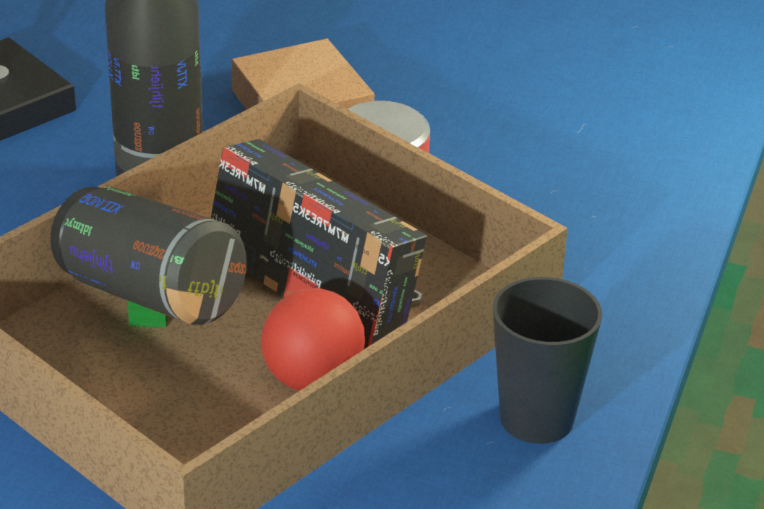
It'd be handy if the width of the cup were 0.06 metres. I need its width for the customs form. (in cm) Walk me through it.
Distance from the camera ≈ 137.3 cm
Opposite edges: (495, 347), (587, 372)
Size in pixels = √((587 - 495)² + (372 - 347)²) = 95 px
Focal length ≈ 1930 px
Actual size = distance from the camera × size in pixels / focal length = 137.3 × 95 / 1930 = 6.8 cm
